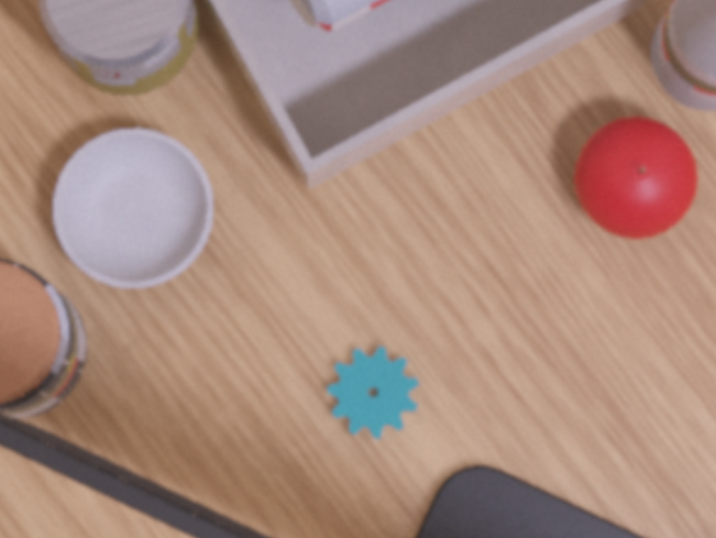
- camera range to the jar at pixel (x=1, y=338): 1.54 metres
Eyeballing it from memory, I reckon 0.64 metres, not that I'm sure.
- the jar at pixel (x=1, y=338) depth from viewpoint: 1.54 metres
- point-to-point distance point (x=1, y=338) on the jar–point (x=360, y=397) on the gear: 0.22 metres
